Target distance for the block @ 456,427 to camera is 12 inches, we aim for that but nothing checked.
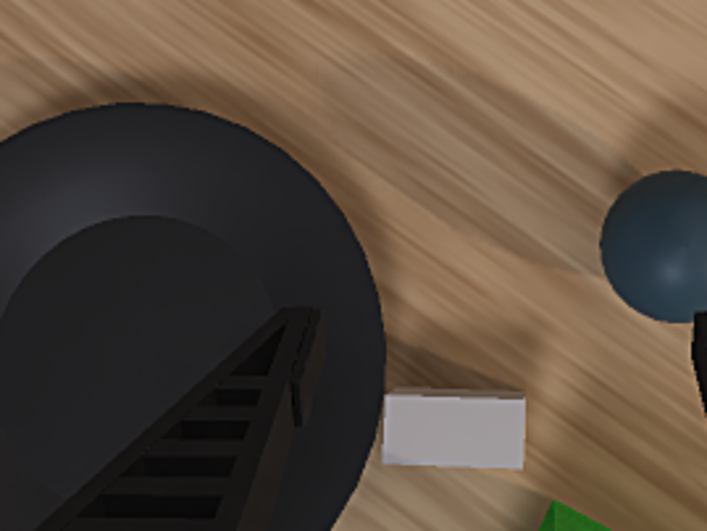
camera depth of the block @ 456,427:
15 inches
